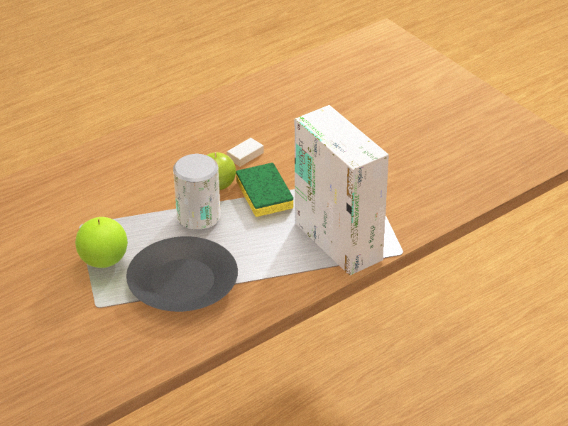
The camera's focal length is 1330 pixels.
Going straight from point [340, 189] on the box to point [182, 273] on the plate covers 1 foot.
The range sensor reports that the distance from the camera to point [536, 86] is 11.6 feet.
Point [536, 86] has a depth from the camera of 11.6 feet.
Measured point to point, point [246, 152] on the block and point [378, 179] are 1.2 feet apart.
